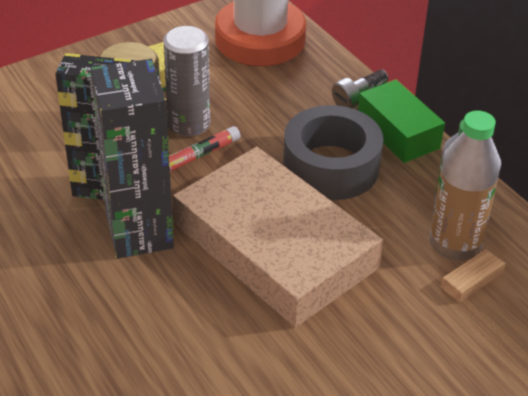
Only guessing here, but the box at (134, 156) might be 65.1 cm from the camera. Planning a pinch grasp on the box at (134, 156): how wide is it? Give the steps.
Distance from the camera ≈ 107.1 cm
Opposite edges: (100, 162), (168, 154)
Span in the image = √((168 - 100)² + (162 - 154)²) = 68 px
Focal length ≈ 1050 px
Real span = distance from the camera · span in the image / focal length = 107.1 · 68 / 1050 = 6.9 cm
